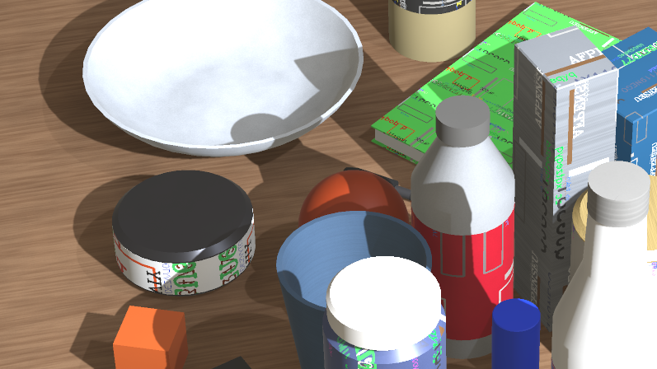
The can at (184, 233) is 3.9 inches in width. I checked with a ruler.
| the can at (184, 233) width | 3.9 inches |
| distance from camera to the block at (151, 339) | 61 inches |
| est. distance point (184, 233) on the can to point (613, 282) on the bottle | 16.2 inches |
